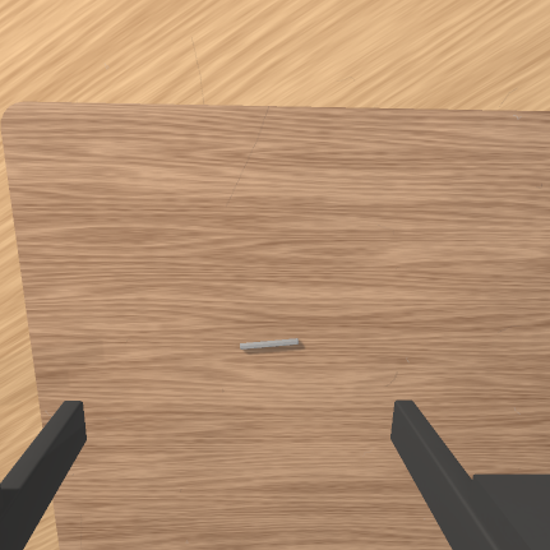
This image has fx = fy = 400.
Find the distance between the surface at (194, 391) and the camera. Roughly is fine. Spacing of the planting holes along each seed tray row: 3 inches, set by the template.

The surface at (194, 391) has a depth from the camera of 9 inches.

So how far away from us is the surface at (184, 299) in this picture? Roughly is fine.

Seen from the camera, the surface at (184, 299) lies at a depth of 9 inches.

